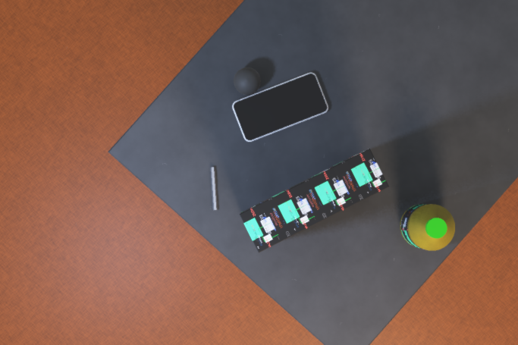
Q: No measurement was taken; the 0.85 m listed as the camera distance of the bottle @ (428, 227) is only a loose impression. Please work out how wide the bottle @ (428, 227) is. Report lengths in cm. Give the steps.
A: Distance from the camera ≈ 188.0 cm
Endpoints: (427, 204), (427, 249)
Apparent span = 249 − 204 = 45 px
Focal length ≈ 1260 px
True span = distance from the camera × apparent span / focal length = 188.0 × 45 / 1260 = 6.7 cm
